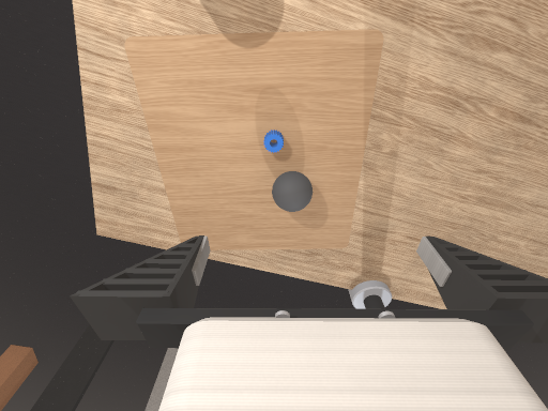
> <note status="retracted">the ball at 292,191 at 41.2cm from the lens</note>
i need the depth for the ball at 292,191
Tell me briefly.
Close to 37.5cm.
